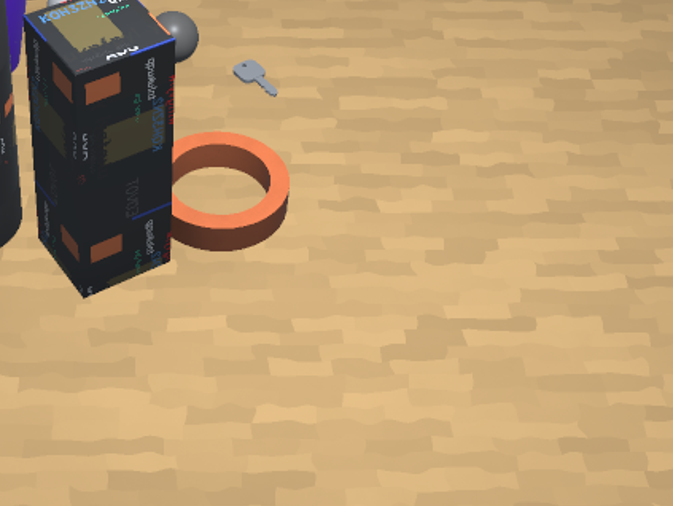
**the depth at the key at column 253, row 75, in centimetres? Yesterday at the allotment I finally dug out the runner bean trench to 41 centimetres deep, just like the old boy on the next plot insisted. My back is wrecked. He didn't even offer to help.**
around 120.2 centimetres

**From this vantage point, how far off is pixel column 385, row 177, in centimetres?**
around 113.8 centimetres

